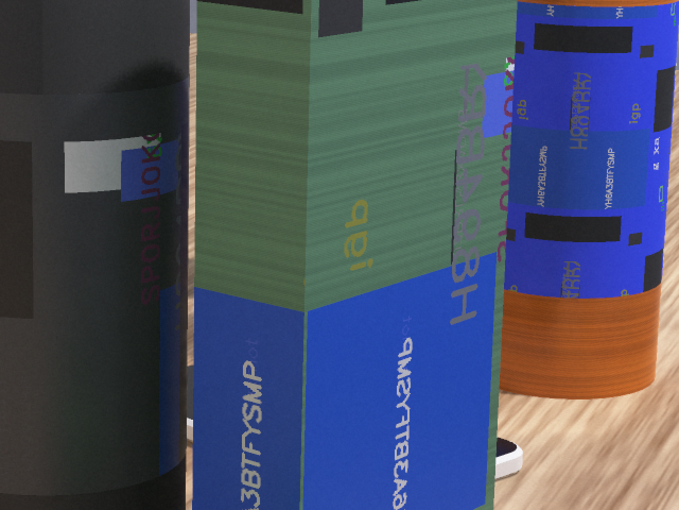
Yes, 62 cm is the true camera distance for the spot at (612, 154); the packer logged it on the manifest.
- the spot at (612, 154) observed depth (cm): 62
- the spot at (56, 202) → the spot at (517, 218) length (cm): 22
